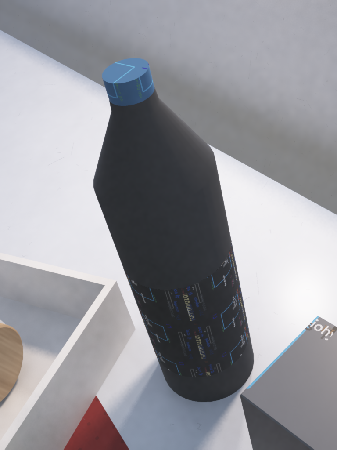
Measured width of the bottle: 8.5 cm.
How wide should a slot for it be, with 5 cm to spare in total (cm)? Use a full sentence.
Going by the figure you gave, it's 13.5 cm.
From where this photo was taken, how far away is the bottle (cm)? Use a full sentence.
The distance between the lens and the bottle is 41.9 cm.
